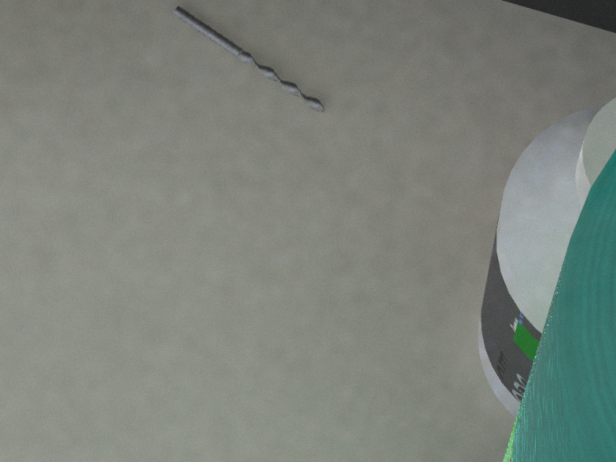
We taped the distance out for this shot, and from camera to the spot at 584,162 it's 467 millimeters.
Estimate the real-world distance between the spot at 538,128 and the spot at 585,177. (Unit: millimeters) 177 millimeters
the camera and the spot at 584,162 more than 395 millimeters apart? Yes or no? Yes
